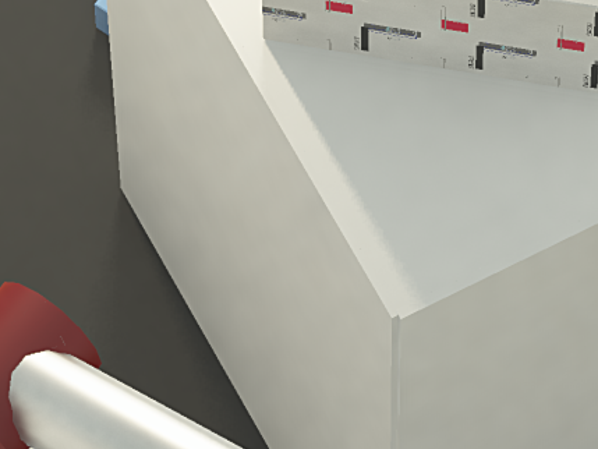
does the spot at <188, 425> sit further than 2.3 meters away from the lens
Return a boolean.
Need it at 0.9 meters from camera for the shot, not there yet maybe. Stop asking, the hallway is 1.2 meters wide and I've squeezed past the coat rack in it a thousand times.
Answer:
True.
